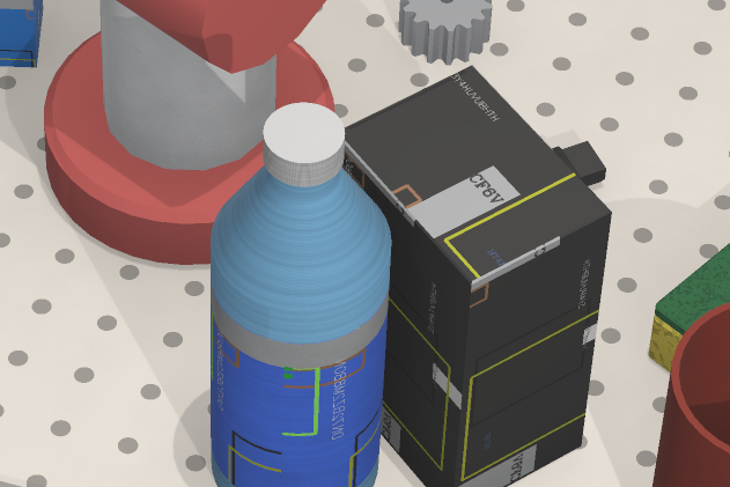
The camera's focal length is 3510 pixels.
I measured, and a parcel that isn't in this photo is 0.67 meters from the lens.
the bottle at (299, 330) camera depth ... 1.32 meters.
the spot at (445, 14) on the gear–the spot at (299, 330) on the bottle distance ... 0.3 meters.
